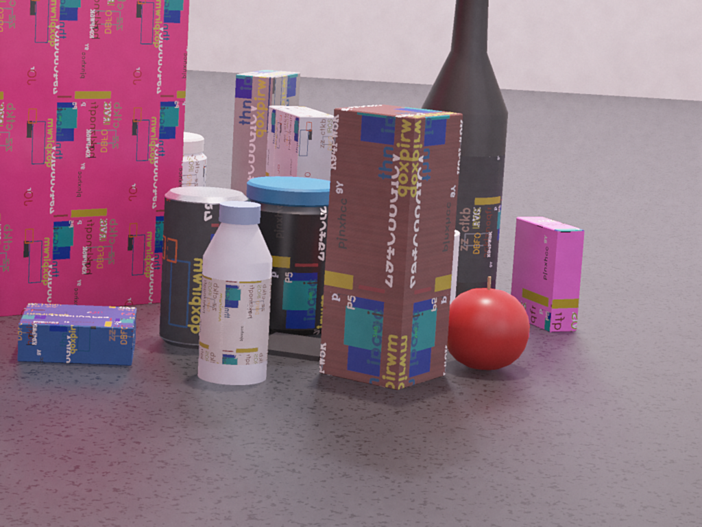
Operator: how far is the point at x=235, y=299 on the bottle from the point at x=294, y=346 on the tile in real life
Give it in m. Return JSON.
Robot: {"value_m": 0.14}
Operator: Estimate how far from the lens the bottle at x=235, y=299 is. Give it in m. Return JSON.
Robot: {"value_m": 1.33}
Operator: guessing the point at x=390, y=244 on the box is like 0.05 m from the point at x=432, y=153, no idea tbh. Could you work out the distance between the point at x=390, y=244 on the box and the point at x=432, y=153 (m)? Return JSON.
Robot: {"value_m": 0.07}
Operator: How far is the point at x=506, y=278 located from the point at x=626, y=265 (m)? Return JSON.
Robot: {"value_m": 0.18}
